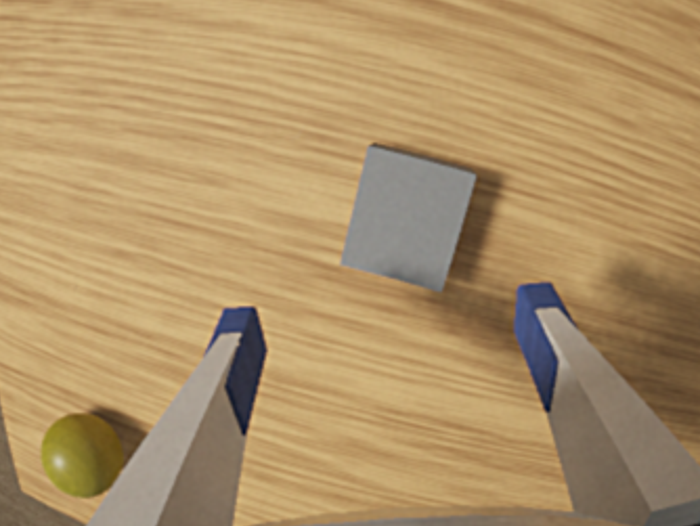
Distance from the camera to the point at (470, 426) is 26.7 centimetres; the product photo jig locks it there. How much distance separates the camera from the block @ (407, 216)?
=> about 21.4 centimetres
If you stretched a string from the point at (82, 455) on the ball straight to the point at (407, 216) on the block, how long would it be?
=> about 24.2 centimetres
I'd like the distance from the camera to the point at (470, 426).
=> 26.7 centimetres
